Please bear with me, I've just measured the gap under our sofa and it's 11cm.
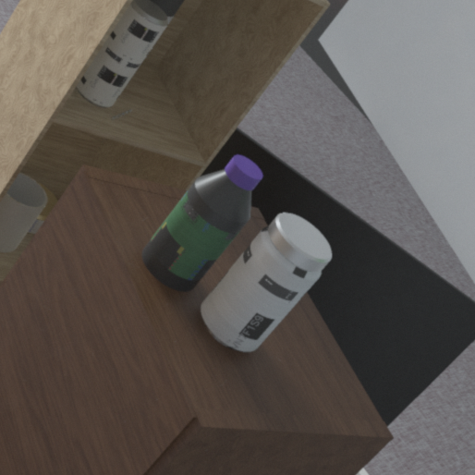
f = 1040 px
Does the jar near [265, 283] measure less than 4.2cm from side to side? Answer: No.
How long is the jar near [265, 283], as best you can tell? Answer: 12.6cm.
